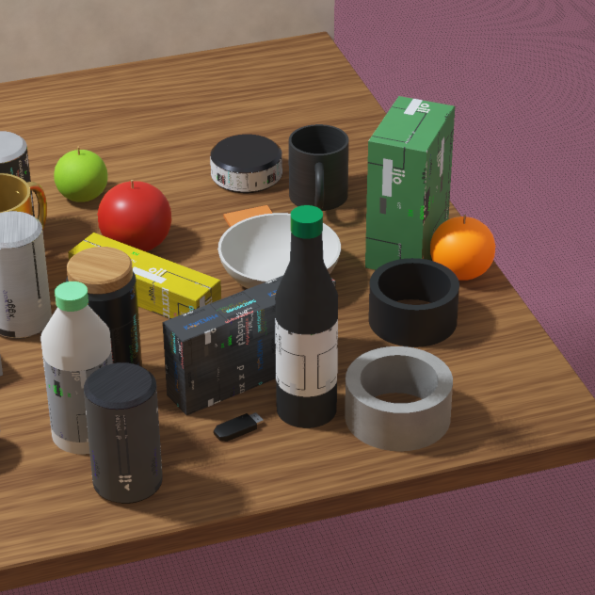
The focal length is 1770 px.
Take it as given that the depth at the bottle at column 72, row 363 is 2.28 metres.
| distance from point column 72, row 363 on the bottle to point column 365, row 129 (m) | 0.96 |
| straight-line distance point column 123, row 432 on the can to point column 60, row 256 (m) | 0.61 |
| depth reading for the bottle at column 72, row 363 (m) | 2.28 |
